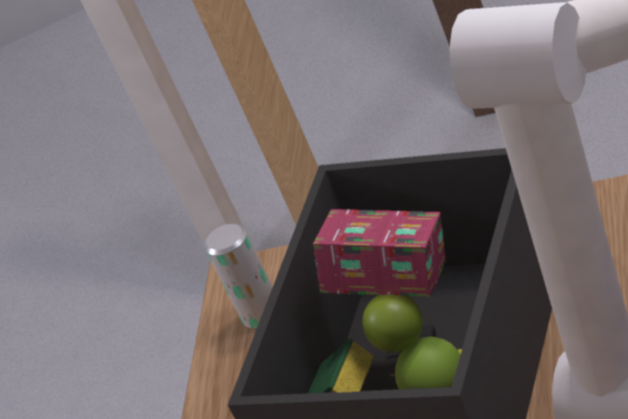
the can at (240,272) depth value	7.7 ft
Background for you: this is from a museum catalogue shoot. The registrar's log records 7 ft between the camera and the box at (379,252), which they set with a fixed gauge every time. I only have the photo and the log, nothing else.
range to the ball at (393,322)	7 ft
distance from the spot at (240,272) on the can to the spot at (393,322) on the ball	0.9 ft
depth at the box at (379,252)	7 ft
